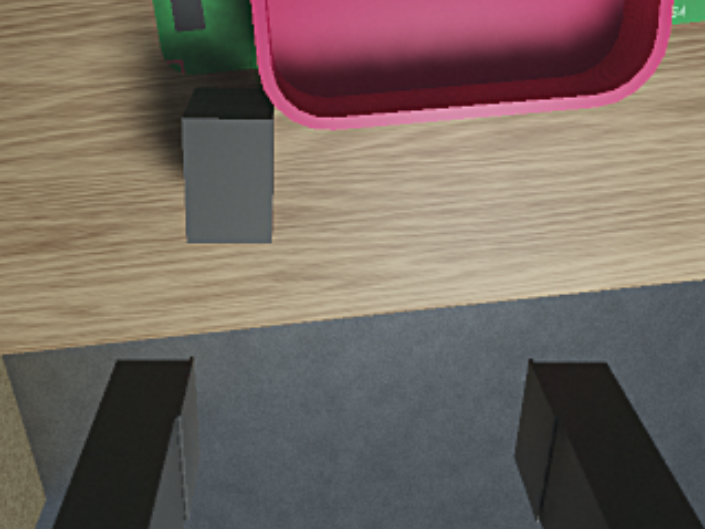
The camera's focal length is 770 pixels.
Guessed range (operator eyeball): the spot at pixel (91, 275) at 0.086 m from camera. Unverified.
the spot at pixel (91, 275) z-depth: 0.451 m.
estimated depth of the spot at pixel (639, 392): 1.639 m.
